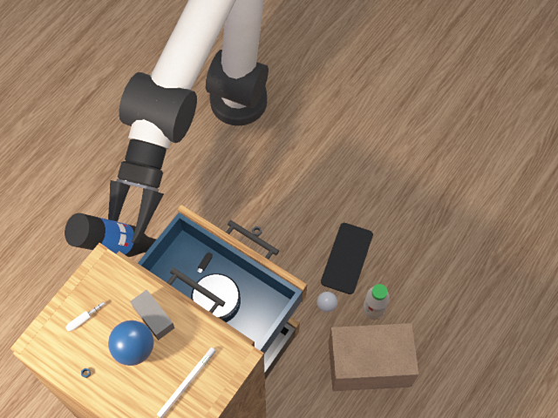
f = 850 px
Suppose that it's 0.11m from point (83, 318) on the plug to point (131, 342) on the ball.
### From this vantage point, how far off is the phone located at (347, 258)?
Roughly 1.76m.

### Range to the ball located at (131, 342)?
Roughly 1.18m.

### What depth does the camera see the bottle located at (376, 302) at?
Roughly 1.64m.

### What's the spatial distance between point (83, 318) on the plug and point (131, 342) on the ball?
0.11m.

